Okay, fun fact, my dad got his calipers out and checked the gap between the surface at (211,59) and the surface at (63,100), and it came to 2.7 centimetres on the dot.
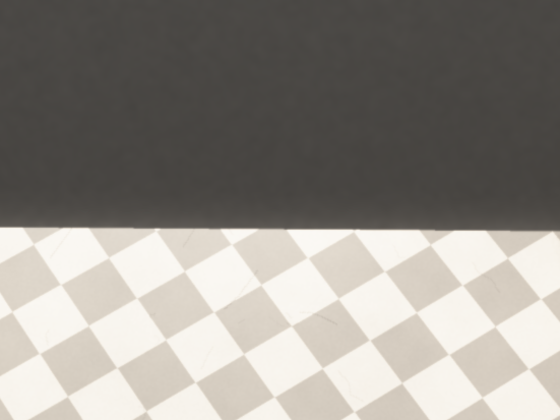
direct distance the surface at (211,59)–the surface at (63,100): 2.7 centimetres
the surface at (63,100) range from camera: 35.1 centimetres
